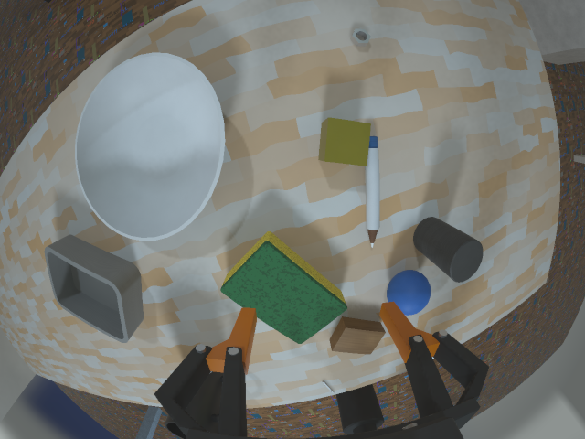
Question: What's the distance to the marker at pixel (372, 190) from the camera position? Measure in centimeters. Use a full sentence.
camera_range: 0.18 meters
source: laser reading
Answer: Seen from the camera, the marker at pixel (372, 190) lies at a depth of 18 centimetres.

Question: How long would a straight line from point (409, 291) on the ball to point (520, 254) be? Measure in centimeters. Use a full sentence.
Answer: As the crow flies, point (409, 291) on the ball to point (520, 254) is 23.6 centimetres.

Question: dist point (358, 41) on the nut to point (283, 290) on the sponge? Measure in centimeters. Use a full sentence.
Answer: The segment joining point (358, 41) on the nut and point (283, 290) on the sponge has a length of 21.6 centimetres.

